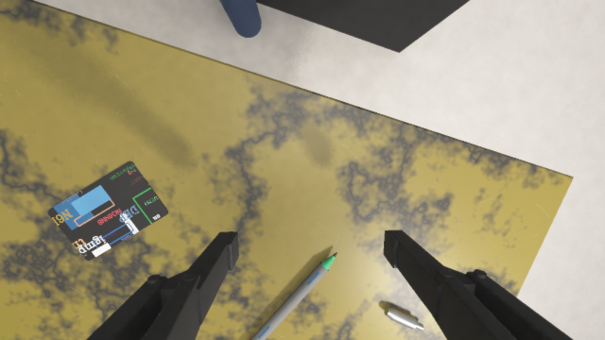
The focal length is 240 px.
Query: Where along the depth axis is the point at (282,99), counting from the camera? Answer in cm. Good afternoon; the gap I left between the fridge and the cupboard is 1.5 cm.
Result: 19.4 cm
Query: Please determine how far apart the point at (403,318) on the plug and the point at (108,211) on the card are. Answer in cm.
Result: 28 cm
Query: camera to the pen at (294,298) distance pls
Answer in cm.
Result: 21.2 cm
